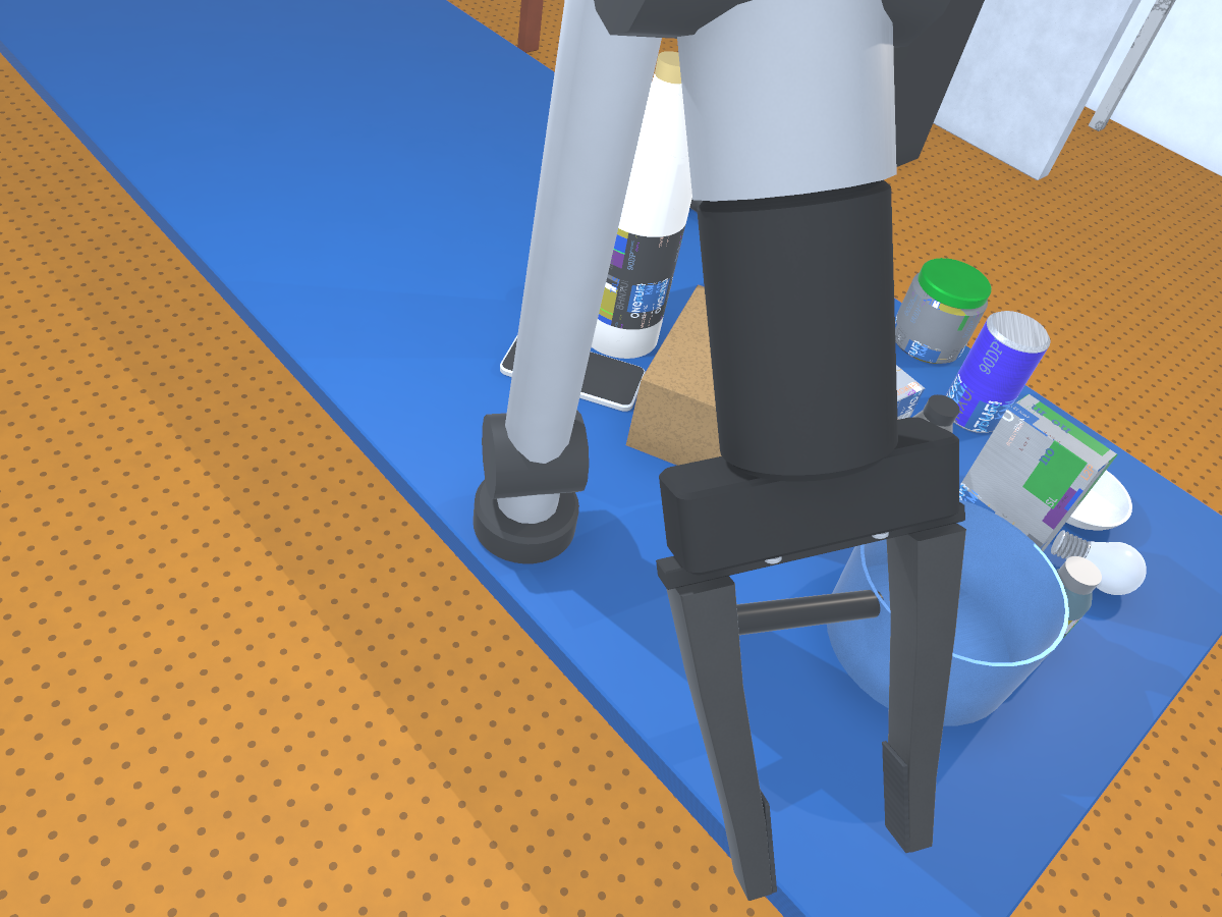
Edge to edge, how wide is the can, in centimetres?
Something like 6.3 cm.
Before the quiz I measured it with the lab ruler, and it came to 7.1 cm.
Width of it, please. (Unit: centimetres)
Using the given value, 7.1 cm.
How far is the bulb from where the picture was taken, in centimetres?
97.4 cm.
